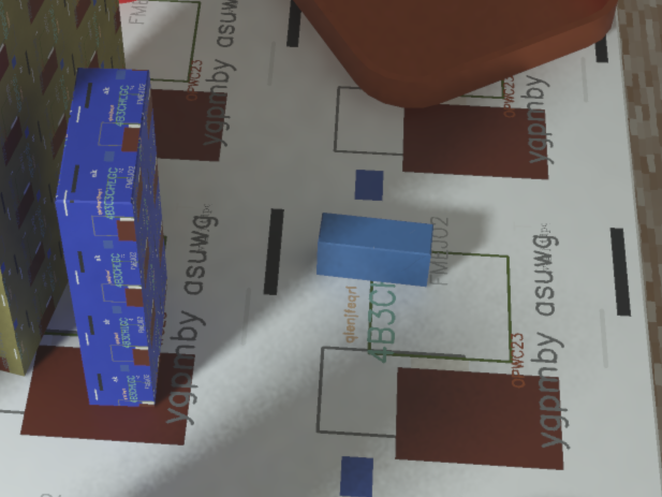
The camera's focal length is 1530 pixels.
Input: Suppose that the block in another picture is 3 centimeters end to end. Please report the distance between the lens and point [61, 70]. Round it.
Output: 82 centimeters
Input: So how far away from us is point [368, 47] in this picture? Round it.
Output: 105 centimeters
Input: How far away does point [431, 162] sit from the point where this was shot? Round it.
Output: 99 centimeters
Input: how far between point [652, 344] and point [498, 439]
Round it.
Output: 111 centimeters
